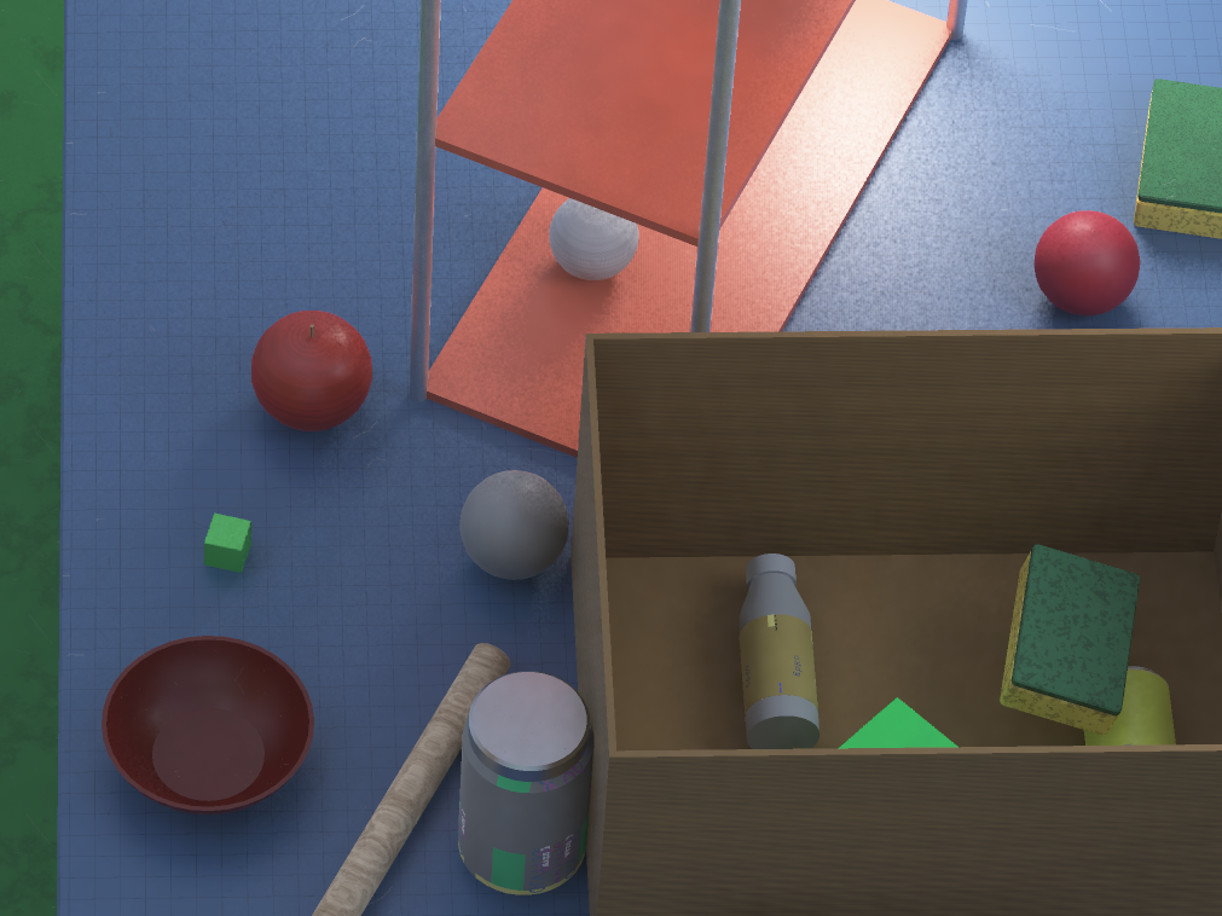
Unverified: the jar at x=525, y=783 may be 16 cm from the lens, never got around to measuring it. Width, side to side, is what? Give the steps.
Depth ≈ 346.0 cm
Edges: (460, 778), (590, 787)
Apparent span = √((590 - 460)² + (787 - 778)²) = 130 px
Focal length ≈ 5990 px
Physical span = depth · apparent span / focal length = 346.0 · 130 / 5990 = 7.5 cm
